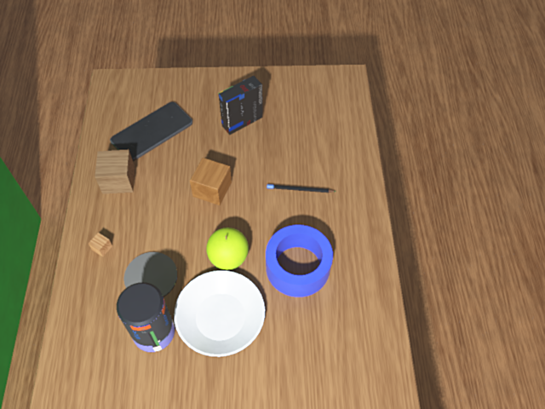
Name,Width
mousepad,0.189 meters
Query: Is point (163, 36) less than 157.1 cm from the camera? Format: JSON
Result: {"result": false}
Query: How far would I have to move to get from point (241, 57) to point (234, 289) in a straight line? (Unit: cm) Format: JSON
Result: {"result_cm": 135}
